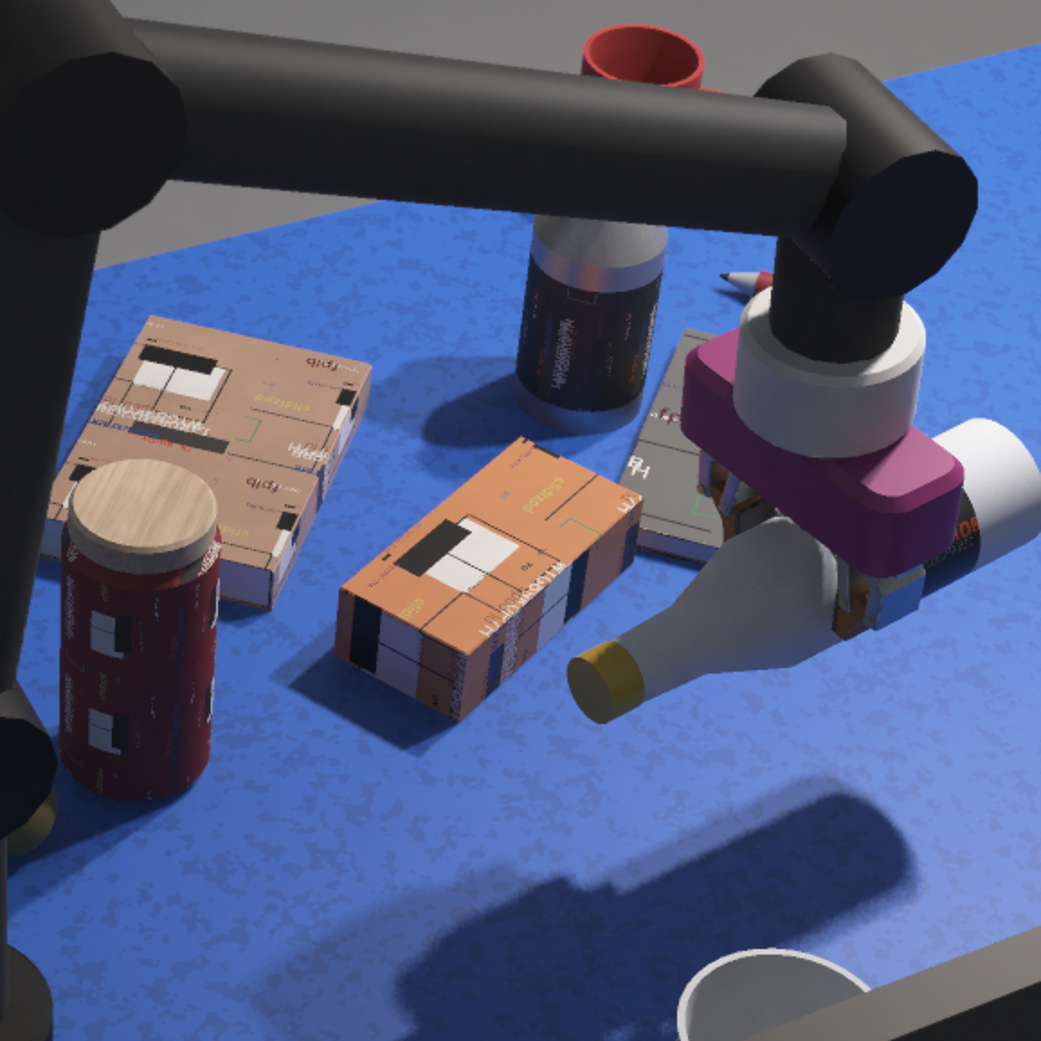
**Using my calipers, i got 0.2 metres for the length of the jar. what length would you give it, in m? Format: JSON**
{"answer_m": 0.2}

